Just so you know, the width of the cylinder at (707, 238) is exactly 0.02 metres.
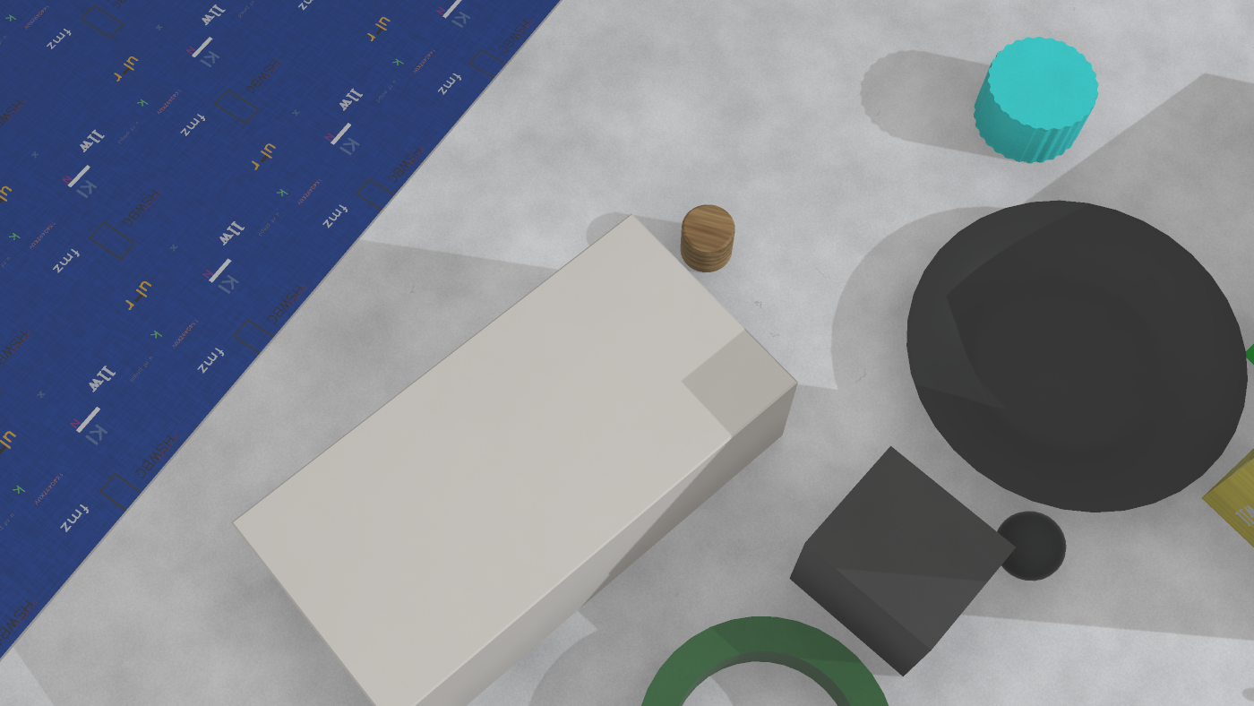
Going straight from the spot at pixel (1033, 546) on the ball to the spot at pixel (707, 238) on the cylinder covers 0.165 metres.
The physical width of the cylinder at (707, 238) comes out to 0.02 metres.
